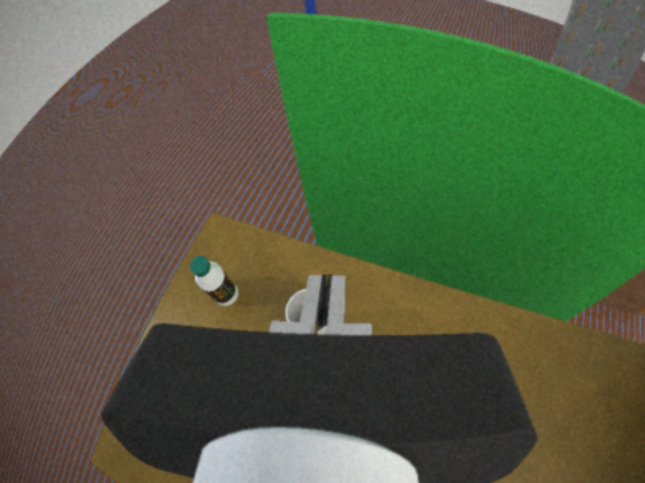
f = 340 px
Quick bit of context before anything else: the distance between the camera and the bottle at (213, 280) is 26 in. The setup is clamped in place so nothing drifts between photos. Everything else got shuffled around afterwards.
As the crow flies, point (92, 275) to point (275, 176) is 65 in.
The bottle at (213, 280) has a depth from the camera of 26 in.
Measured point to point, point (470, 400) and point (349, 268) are 26 in apart.
